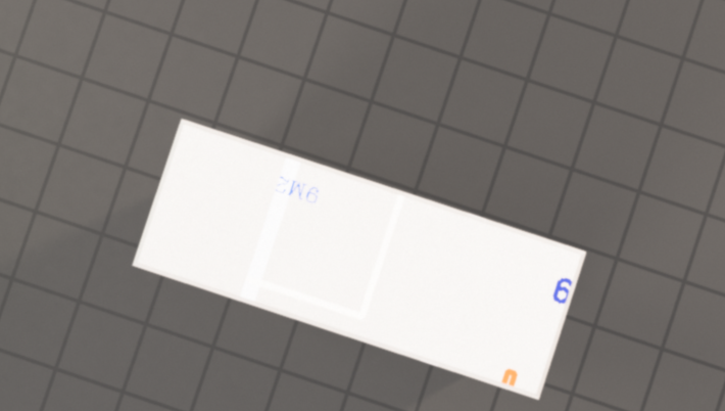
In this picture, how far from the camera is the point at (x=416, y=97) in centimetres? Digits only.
32.4
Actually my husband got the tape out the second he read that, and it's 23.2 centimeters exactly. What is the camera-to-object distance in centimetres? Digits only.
23.2
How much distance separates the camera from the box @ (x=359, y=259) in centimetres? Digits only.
16.6
